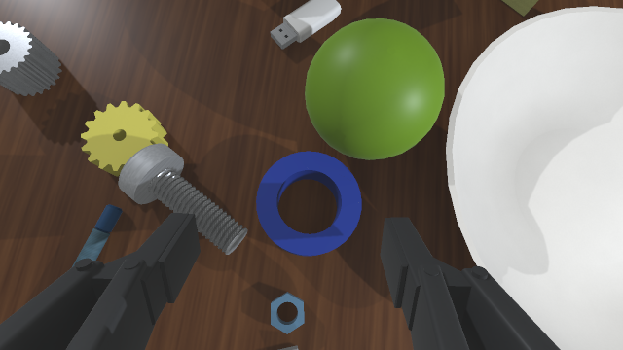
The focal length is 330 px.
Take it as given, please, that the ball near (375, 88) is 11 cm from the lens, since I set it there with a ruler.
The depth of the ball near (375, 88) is 11 cm.
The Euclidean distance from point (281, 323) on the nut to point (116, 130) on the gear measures 11 cm.
